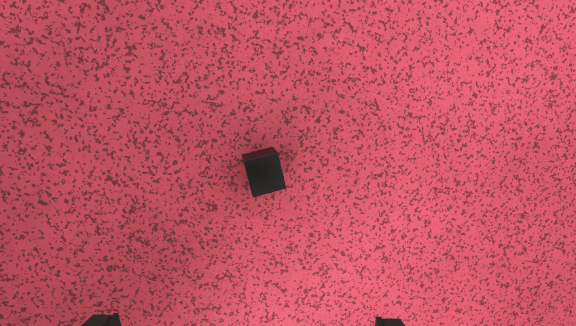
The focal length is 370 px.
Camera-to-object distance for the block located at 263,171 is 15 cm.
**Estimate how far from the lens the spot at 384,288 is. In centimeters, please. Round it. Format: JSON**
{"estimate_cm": 19}

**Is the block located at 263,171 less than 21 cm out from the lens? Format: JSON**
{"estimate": true}

